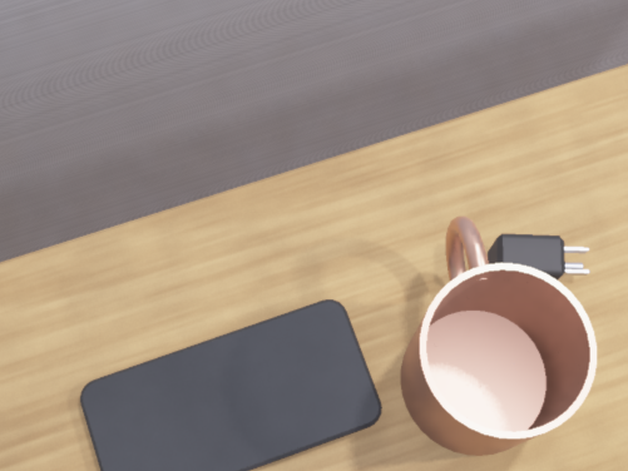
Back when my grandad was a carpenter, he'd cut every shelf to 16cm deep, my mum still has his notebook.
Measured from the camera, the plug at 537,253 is 57cm away.
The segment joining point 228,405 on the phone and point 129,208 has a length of 84cm.
